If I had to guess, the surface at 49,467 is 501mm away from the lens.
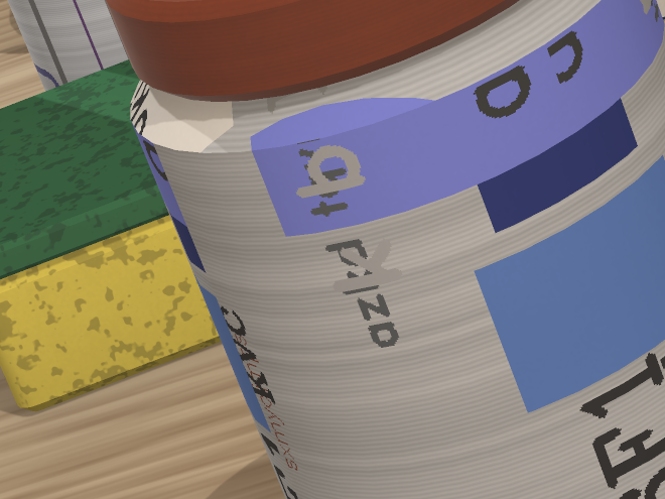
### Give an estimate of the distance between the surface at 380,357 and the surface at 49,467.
Measured point to point, the surface at 380,357 and the surface at 49,467 are 160mm apart.

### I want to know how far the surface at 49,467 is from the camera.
Relative to the camera, the surface at 49,467 sits at a depth of 684mm.

